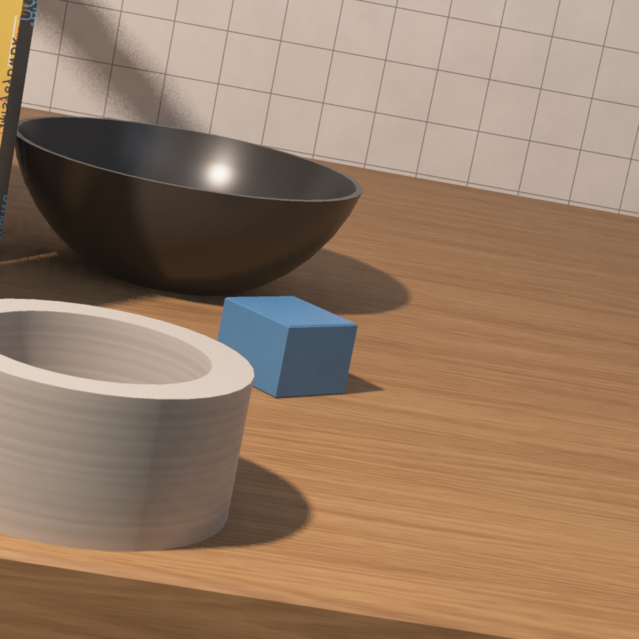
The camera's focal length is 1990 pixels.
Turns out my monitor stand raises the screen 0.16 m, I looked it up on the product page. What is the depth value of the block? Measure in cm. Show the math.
Actual size ≈ 5.4 cm
Edge pixels: (218, 334), (350, 359)
Size in the image = √((350 − 218)² + (359 − 334)²) = 134 px
Depth = focal length × actual size ÷ size in the image = 1990 × 5.4 ÷ 134 = 80.2 cm
